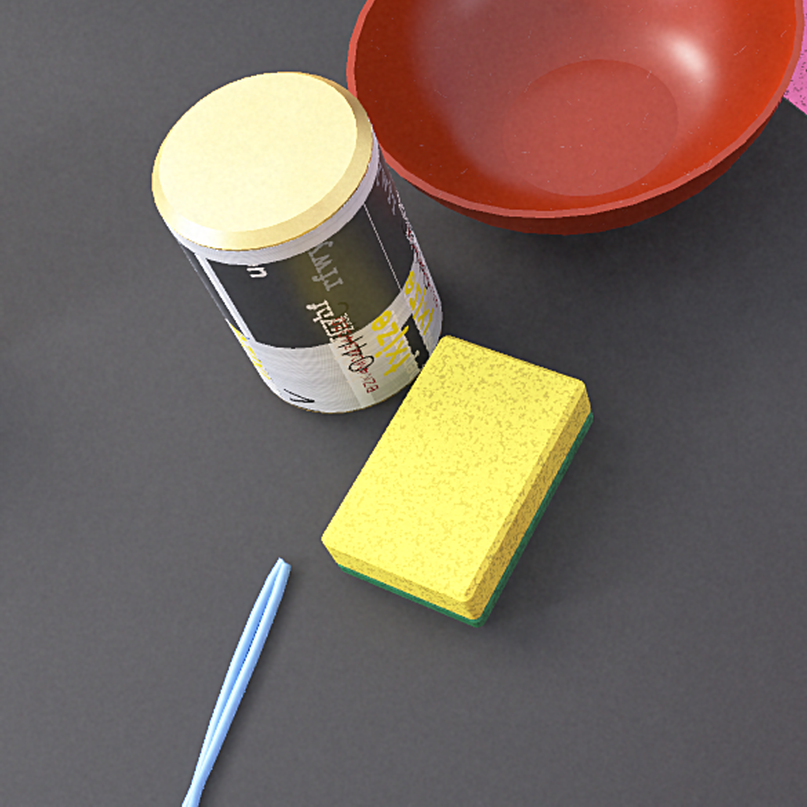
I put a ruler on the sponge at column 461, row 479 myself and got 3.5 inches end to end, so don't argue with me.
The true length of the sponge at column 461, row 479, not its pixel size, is 3.5 inches.
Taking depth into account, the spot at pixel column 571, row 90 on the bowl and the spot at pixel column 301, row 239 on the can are 7.2 inches apart.
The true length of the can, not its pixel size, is 4.8 inches.
